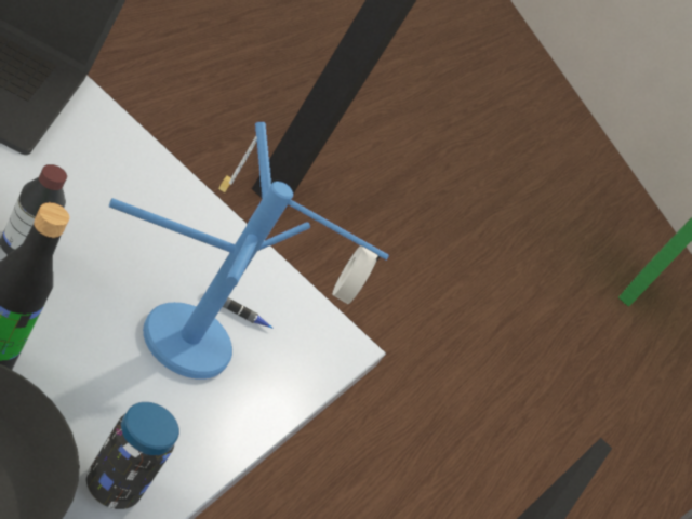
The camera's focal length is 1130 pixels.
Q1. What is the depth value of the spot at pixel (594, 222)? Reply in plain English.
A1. It's 3934 millimeters away.

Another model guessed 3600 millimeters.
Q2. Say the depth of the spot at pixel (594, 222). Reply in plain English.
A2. Depth: 3934 millimeters.

